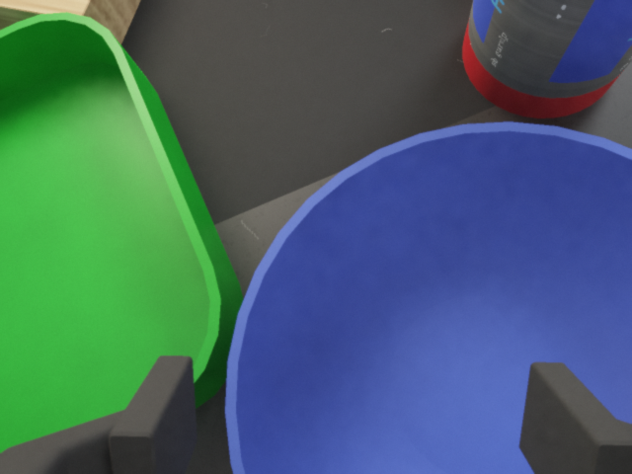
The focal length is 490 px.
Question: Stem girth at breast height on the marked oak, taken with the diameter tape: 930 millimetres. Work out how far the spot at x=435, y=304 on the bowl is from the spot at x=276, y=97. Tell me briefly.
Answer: Looks like 110 millimetres.

